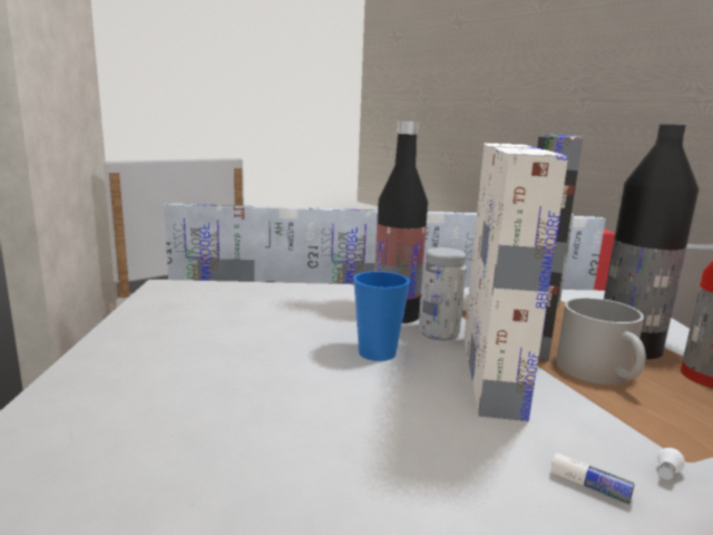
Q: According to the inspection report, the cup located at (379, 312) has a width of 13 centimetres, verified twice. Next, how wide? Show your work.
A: Physical span = 13.0 cm (given)
No estimate is needed, so the answer is 13.0 cm.
